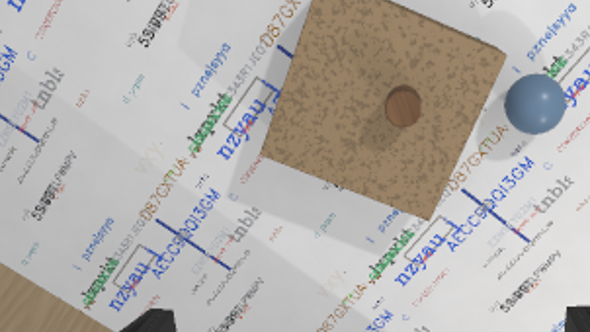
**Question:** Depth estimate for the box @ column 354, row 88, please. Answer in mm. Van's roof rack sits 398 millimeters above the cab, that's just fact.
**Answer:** 370 millimeters

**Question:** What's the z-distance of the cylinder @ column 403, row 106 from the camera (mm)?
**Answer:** 343 millimeters

